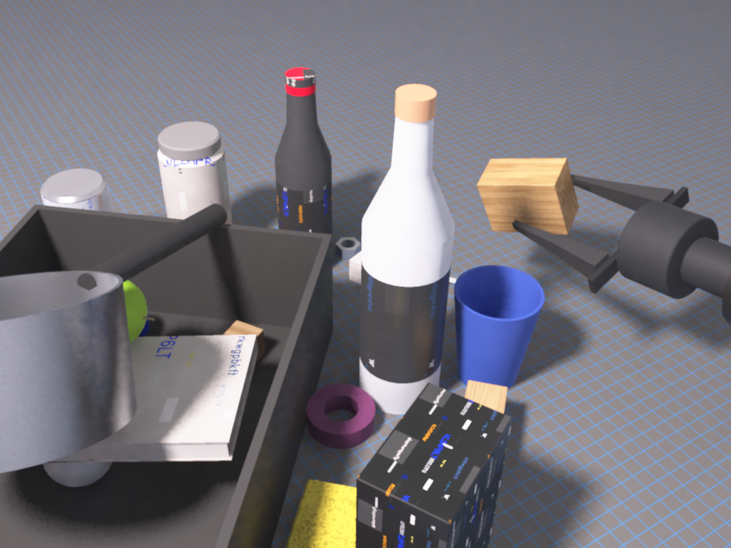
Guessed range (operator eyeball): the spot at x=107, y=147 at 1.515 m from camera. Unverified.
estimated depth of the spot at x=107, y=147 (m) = 1.132
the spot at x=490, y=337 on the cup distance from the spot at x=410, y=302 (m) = 0.094
